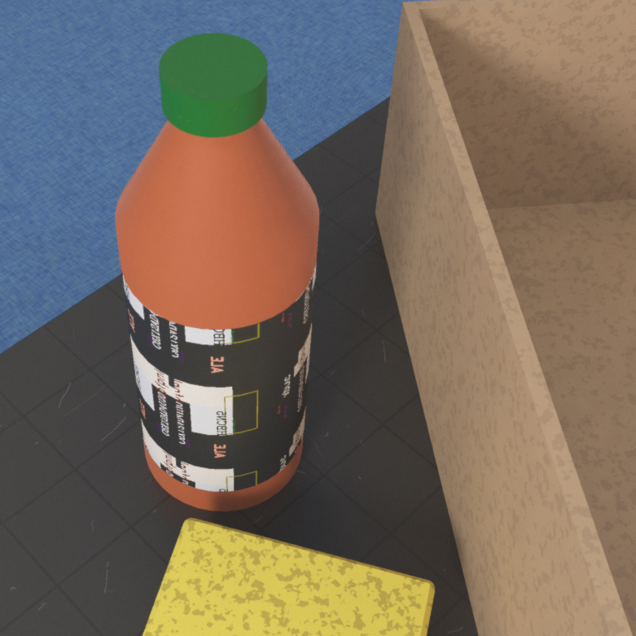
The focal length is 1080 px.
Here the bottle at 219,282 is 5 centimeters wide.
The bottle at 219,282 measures 5 centimeters across.
